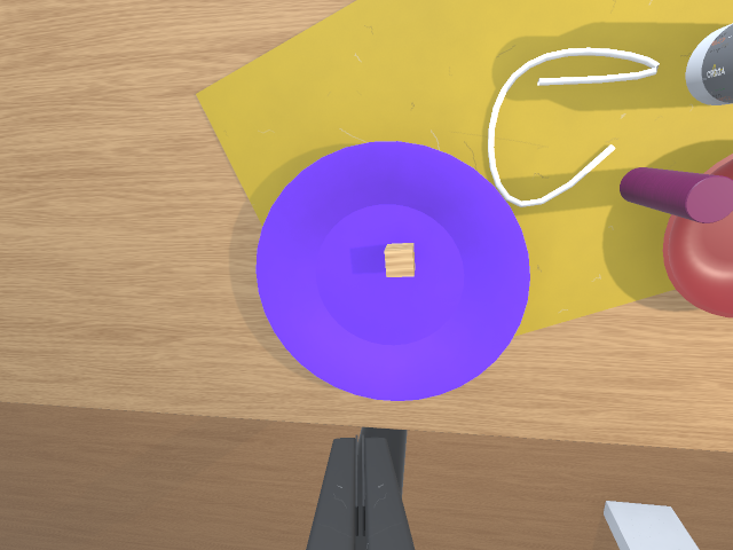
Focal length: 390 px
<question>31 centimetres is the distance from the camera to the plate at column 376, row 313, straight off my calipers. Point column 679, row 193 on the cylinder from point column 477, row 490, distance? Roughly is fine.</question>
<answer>149 centimetres.</answer>
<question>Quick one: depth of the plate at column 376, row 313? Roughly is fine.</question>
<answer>31 centimetres.</answer>
